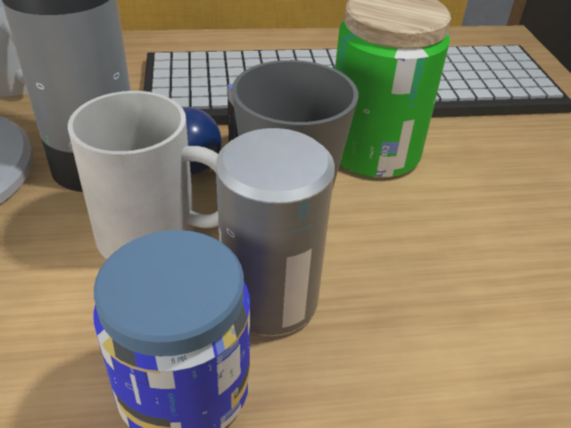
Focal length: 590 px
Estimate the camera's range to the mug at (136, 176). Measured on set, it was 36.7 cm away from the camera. 36.7 cm
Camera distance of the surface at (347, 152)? 50 cm
